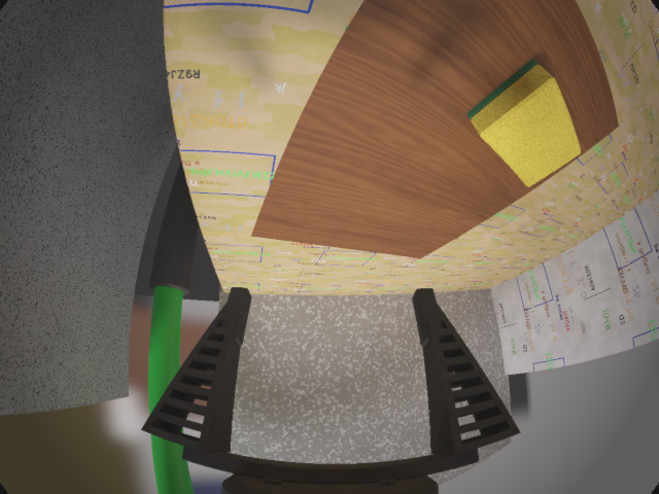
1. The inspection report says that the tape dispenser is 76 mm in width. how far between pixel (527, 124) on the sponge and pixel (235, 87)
It's about 200 mm.
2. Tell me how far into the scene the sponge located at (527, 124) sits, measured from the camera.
About 124 mm.
